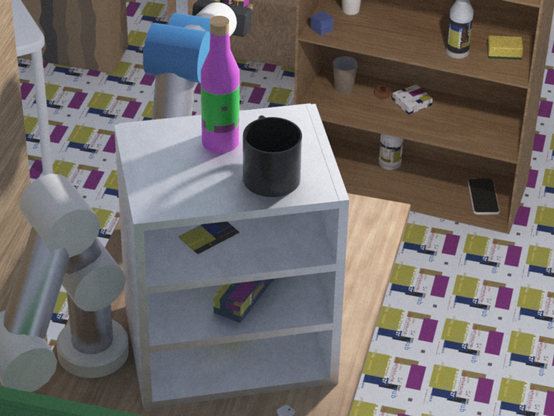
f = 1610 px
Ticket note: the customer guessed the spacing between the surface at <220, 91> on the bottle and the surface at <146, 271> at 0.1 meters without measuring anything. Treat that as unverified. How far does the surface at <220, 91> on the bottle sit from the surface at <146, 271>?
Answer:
I'd say 0.31 meters.
